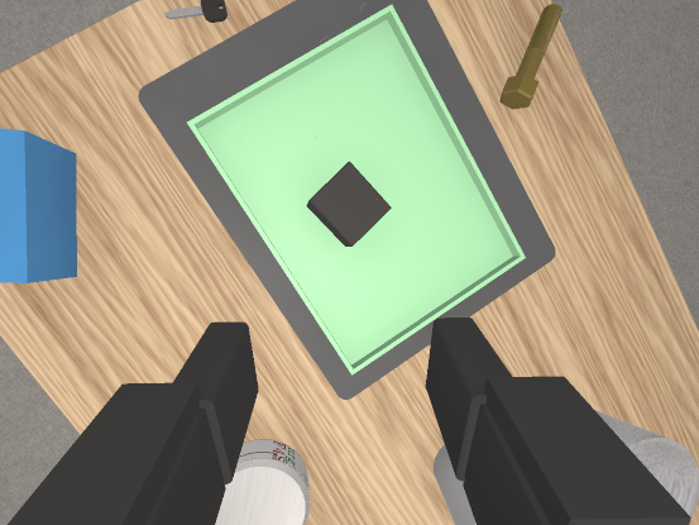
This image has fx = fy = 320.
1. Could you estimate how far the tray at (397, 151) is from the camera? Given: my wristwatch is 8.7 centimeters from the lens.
29 centimeters
